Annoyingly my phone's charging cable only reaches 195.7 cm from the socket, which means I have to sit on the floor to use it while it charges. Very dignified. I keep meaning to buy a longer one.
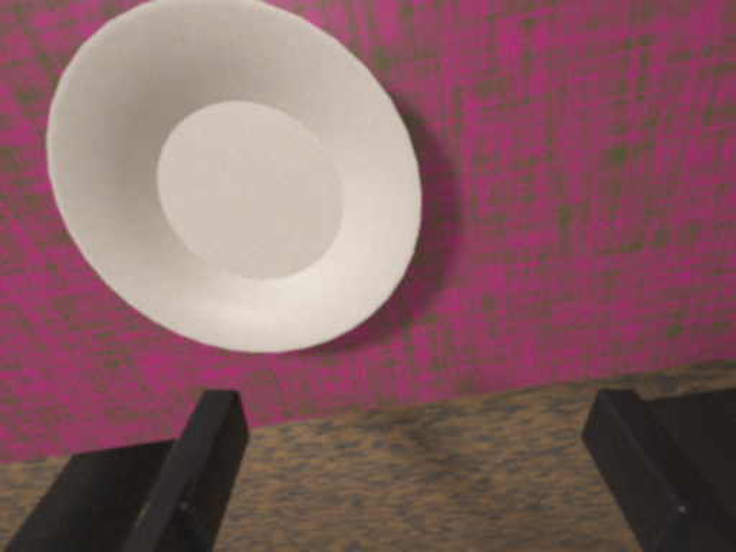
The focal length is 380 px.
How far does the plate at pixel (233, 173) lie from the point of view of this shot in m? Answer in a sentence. The camera is 0.158m from the plate at pixel (233, 173).
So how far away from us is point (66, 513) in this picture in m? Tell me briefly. Roughly 0.336m.
